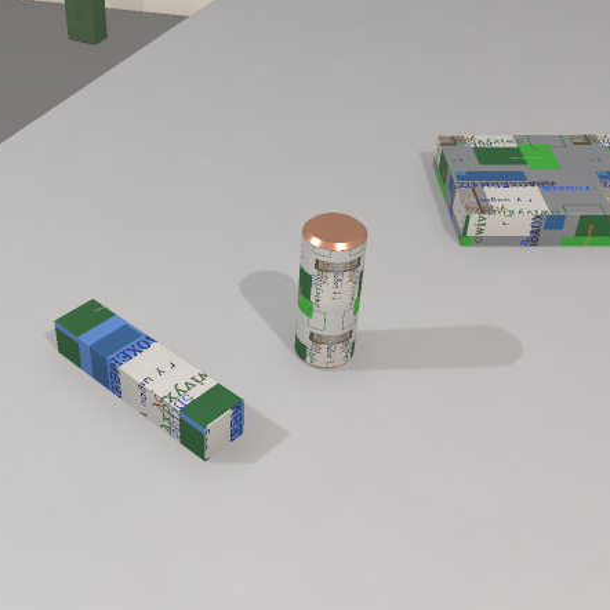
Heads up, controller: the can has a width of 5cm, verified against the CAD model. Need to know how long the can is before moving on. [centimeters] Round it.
13

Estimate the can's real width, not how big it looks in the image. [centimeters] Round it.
5

